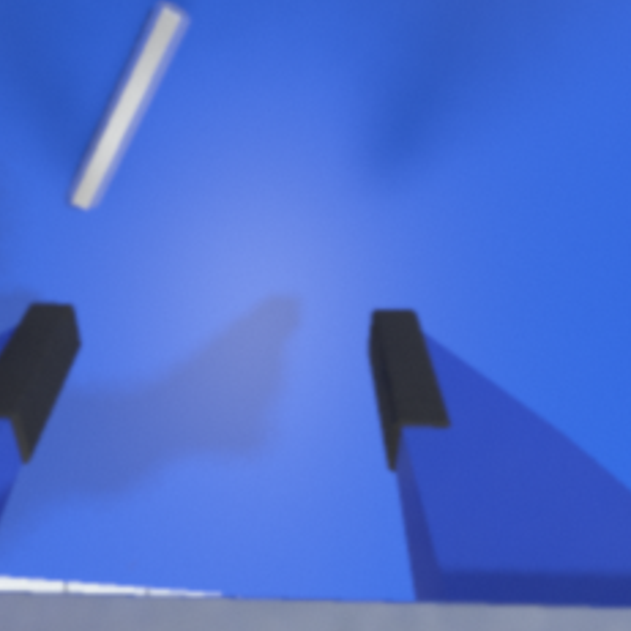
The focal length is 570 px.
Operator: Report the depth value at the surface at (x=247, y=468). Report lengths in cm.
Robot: 17 centimetres
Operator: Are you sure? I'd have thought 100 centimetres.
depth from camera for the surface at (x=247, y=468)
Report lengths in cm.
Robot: 17 centimetres
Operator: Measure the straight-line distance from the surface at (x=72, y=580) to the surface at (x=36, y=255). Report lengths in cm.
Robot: 13 centimetres
